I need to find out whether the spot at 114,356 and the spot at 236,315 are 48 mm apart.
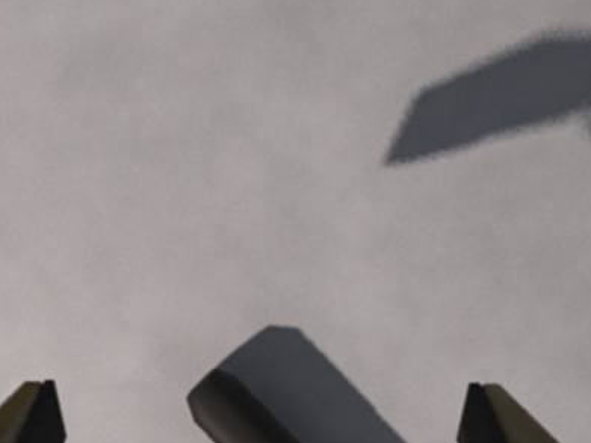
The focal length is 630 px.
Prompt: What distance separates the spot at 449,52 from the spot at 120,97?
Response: about 104 mm

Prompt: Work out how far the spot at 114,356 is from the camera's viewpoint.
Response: about 193 mm

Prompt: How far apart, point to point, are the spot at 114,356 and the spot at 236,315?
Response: about 40 mm

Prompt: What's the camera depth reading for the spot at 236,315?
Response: about 195 mm

